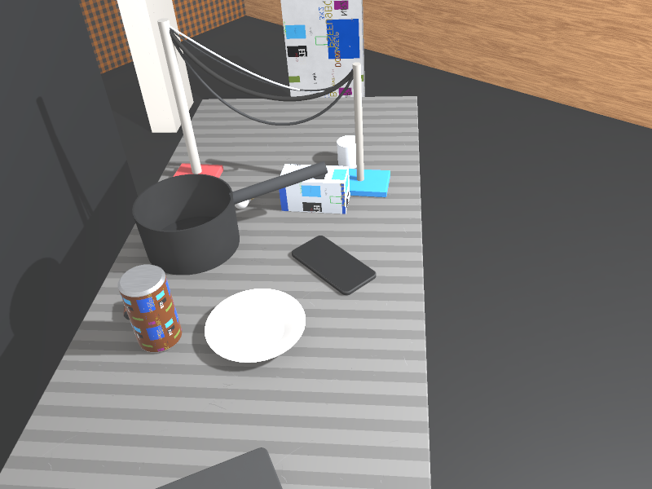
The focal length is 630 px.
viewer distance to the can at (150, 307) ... 34 in
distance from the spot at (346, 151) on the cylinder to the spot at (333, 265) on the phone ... 12 in
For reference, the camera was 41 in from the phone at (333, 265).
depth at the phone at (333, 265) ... 41 in
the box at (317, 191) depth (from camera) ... 45 in
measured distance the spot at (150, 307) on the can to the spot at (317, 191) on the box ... 16 in
